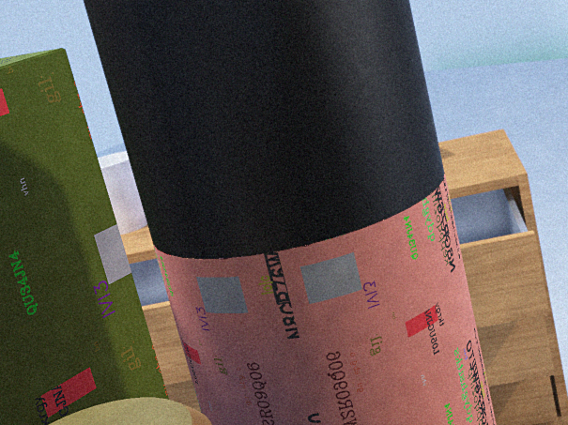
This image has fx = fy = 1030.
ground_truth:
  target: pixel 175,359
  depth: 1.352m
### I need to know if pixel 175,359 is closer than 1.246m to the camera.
No.

